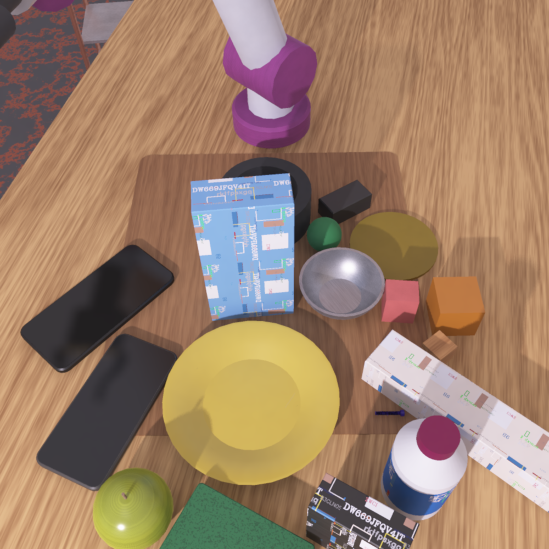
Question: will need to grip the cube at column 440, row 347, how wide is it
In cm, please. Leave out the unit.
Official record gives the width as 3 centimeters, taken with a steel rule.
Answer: 3

